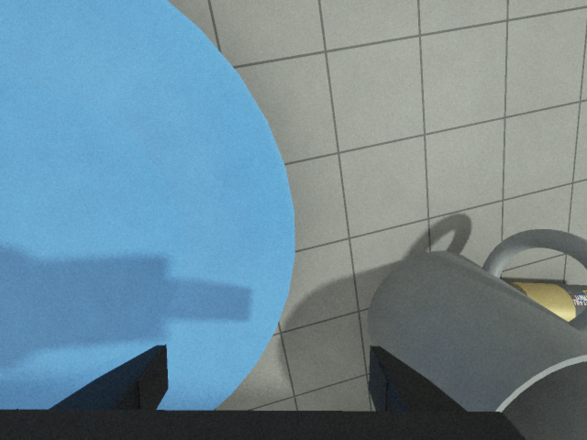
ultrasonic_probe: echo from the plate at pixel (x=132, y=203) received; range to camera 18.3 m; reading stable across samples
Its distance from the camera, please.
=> It looks closer to 18.3 cm, so I'd double-check that 18.3 m.
